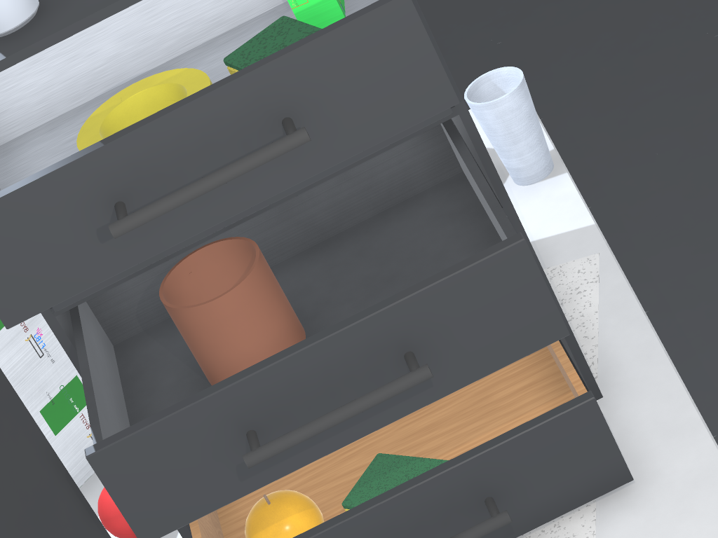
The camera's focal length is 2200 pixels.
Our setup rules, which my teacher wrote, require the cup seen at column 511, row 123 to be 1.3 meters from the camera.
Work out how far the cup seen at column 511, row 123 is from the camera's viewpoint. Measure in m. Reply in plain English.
I'd say 2.25 m.
